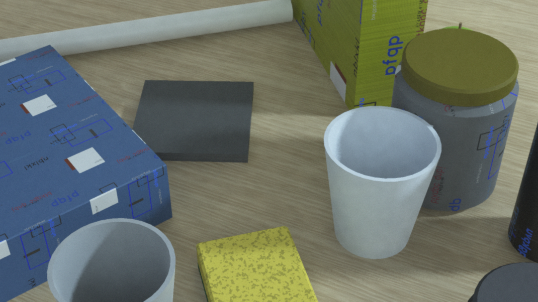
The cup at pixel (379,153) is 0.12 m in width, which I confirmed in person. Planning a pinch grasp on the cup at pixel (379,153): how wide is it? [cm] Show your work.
True size = 12.0 cm (as stated)
No estimate is needed, so the answer is 12.0 cm.
